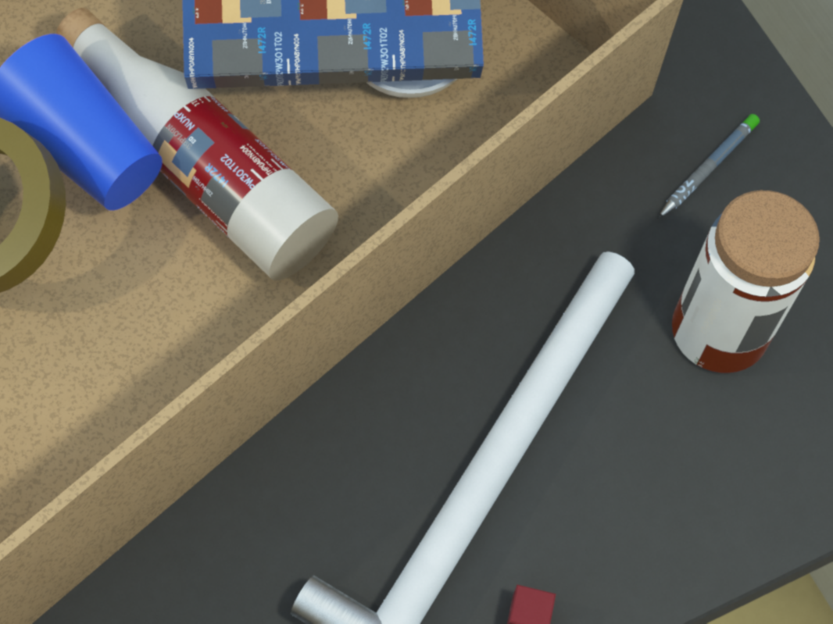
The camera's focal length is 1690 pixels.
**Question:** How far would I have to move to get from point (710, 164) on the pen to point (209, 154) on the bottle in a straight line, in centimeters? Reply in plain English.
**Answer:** My estimate is 34 cm.

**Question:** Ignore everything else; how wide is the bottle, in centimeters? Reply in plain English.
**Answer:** I'd estimate 6 cm.

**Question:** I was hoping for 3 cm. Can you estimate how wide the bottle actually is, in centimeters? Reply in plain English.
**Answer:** 6 cm

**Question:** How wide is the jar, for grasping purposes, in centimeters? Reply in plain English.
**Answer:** Approximately 6 cm.

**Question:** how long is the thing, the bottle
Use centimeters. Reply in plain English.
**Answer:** around 24 cm

